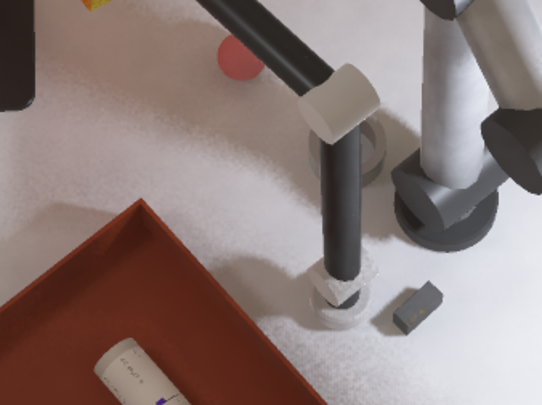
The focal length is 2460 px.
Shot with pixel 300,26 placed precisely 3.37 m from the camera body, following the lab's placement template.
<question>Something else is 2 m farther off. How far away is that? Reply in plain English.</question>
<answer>It works out to 5.37 m.</answer>
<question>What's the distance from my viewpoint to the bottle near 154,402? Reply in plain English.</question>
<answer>3.1 m from the camera.</answer>
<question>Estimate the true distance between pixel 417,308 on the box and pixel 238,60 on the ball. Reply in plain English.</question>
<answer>Straight line: 0.42 m.</answer>
